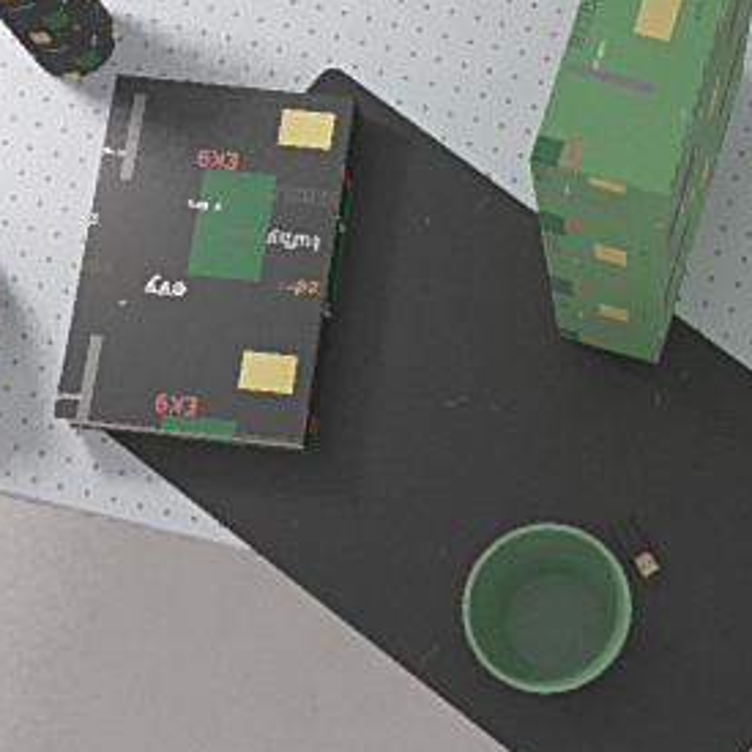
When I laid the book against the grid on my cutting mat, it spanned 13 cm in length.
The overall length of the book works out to 13 cm.
